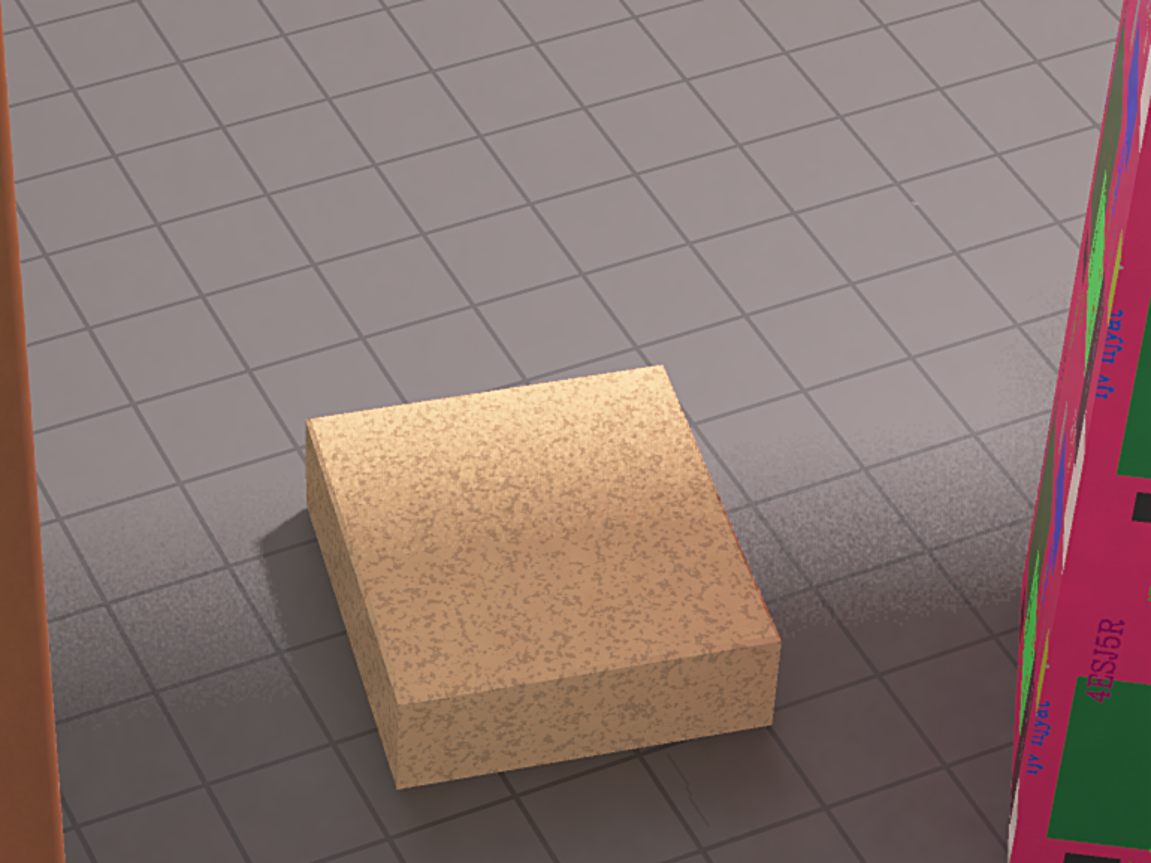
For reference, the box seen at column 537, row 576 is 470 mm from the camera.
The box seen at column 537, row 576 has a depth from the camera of 470 mm.
